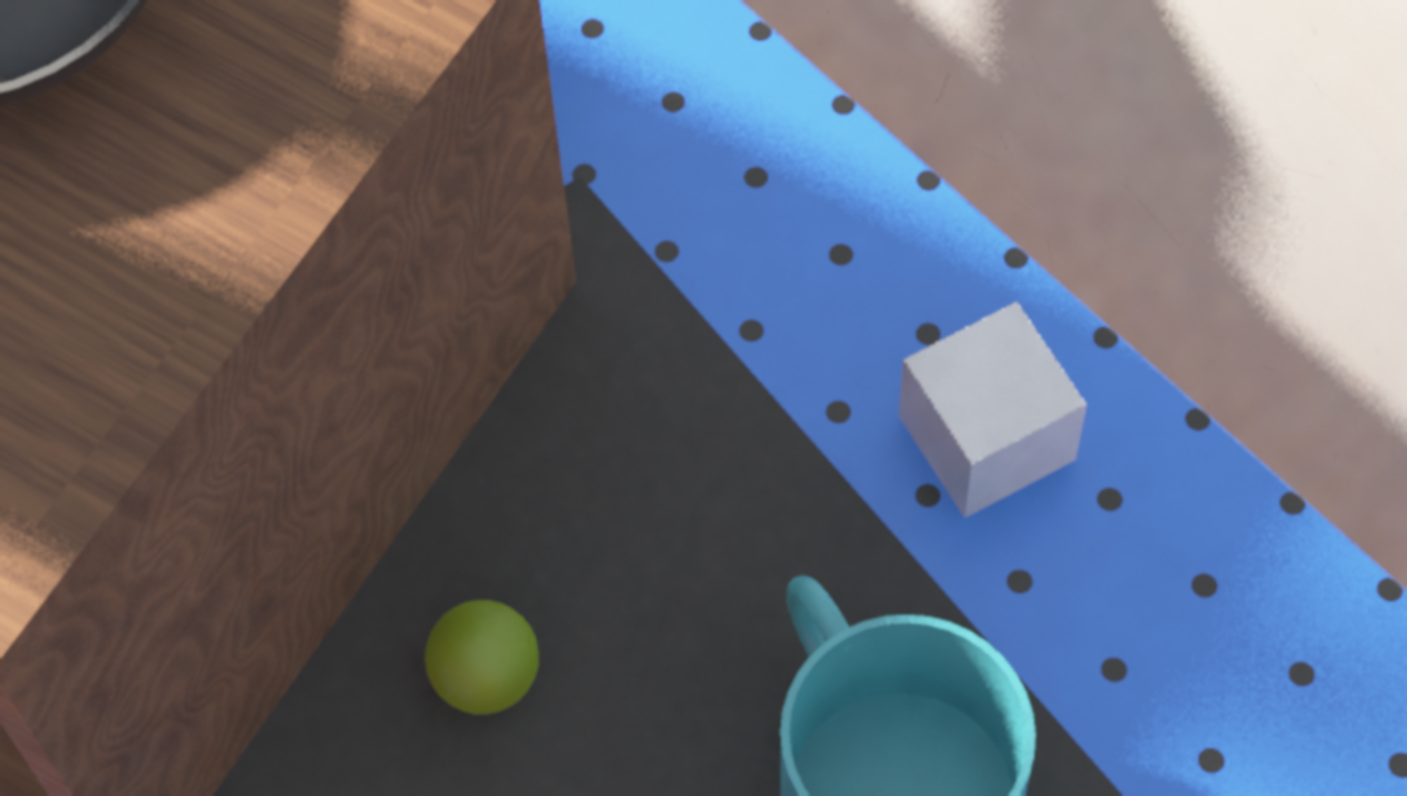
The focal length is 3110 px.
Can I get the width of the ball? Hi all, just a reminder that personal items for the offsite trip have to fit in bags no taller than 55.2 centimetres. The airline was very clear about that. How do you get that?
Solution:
Depth ≈ 116.5 cm
Edge pixels: (431, 632), (532, 682)
Apparent span = √((532 − 431)² + (682 − 632)²) = 113 px
Actual span = depth × apparent span ÷ focal length = 116.5 × 113 ÷ 3110 = 4.2 cm
